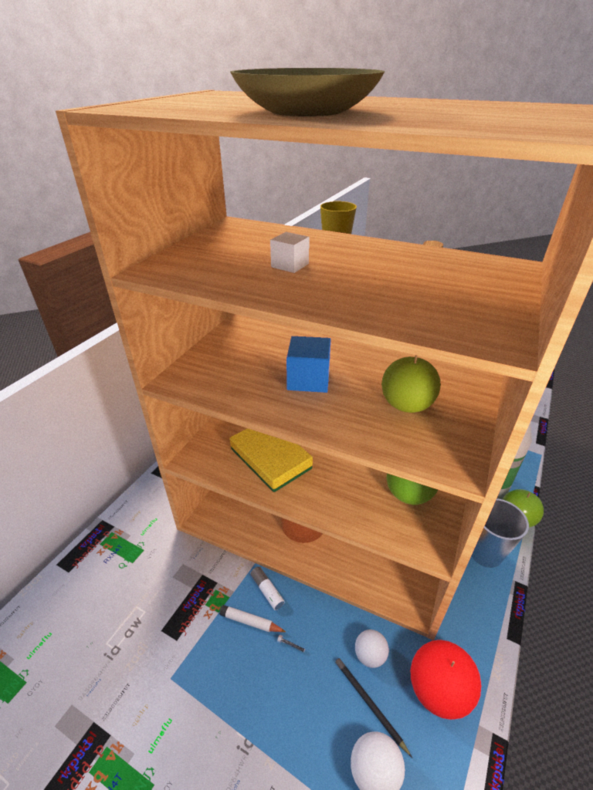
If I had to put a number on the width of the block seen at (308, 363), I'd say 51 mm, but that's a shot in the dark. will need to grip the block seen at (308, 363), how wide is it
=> Approx. 50 mm
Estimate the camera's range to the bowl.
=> Approx. 304 mm
